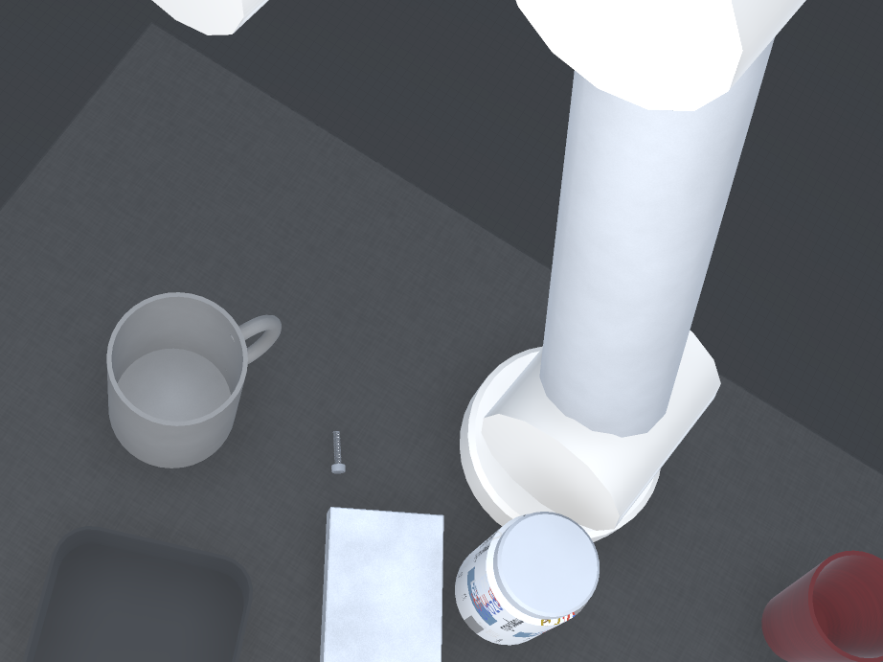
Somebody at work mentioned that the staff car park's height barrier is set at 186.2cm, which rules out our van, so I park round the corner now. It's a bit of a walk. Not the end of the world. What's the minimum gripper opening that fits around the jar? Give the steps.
Depth ≈ 88.8 cm
Edges: (500, 527), (552, 627)
Size in the image = √((552 - 500)² + (627 - 527)²) = 113 px
Focal length ≈ 1440 px
Real size = depth × size in the image / focal length = 88.8 × 113 / 1440 = 7.0 cm
